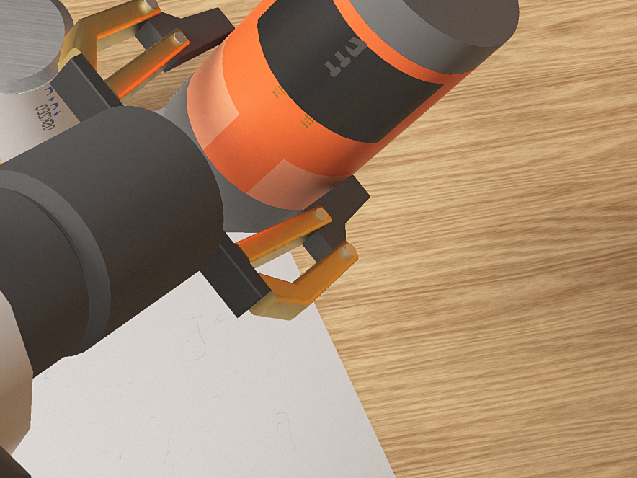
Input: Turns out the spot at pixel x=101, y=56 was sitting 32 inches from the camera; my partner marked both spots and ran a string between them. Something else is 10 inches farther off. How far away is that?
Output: 42 inches.
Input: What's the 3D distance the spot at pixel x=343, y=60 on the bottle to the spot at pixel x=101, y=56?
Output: Roughly 14.3 inches.
